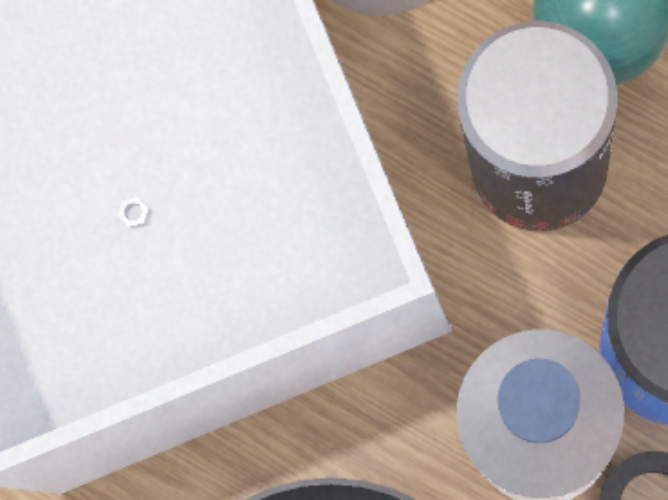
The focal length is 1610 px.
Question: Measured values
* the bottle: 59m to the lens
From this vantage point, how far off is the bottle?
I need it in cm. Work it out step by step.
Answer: 59m can't be right, so I'll go by the picture.
True size ≈ 6.6 cm
Edges: (481, 354), (600, 472)
Size in the image = √((600 - 481)² + (472 - 354)²) = 168 px
Distance = focal length × true size / size in the image = 1610 × 6.6 / 168 = 63.2 cm
